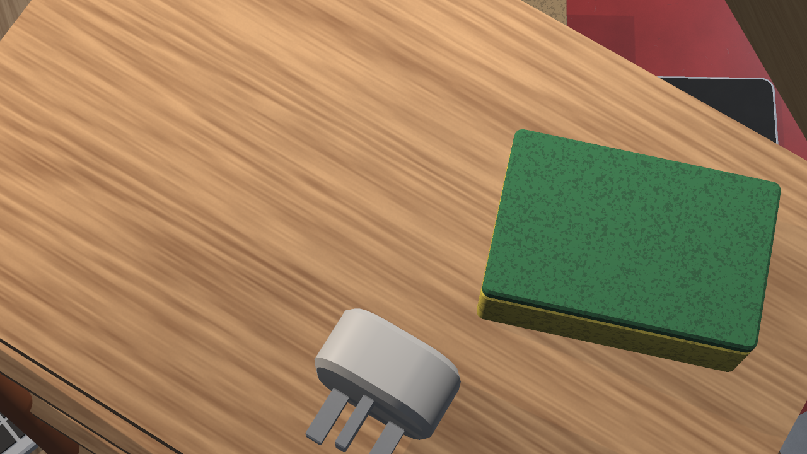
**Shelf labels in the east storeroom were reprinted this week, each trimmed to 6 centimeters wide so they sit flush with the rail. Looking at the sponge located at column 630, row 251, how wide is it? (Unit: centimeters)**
9.3 cm.

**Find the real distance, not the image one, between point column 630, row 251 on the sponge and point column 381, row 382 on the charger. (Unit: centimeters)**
9.6 cm.

